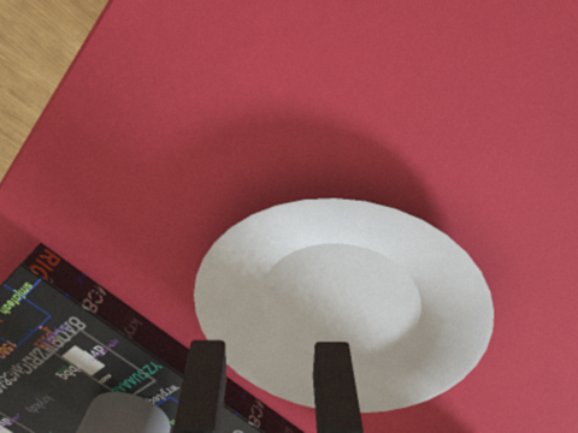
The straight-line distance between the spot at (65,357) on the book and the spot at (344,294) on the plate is 16cm.
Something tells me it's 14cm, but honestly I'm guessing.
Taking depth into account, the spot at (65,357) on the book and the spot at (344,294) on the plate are 16cm apart.
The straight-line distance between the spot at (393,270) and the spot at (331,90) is 9cm.
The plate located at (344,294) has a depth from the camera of 27cm.
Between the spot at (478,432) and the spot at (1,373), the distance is 28cm.
